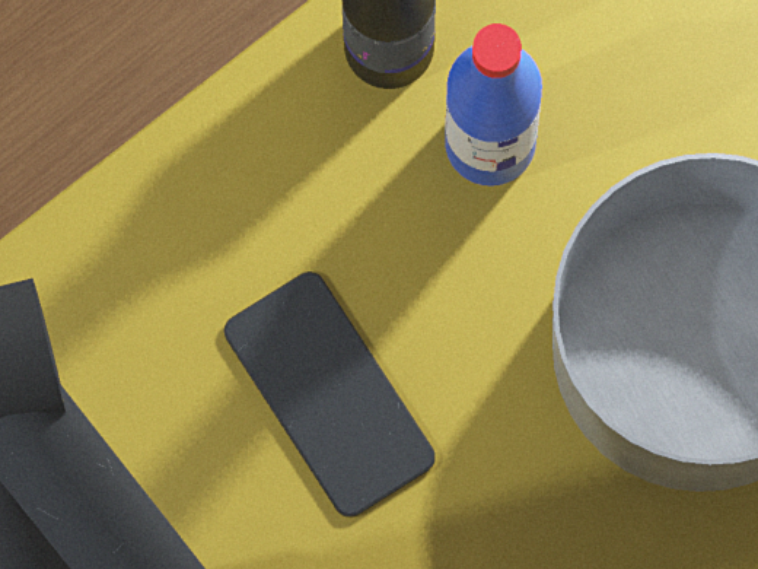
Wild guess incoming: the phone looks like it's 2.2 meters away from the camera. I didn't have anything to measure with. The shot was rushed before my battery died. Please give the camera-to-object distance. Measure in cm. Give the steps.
Real size ≈ 7.4 cm
Edge pixels: (281, 425), (376, 363)
Apparent size = √((376 - 281)² + (425 - 363)²) = 113 px
Focal length ≈ 4650 px
Depth = focal length × real size / apparent size = 4650 × 7.4 / 113 = 304.5 cm
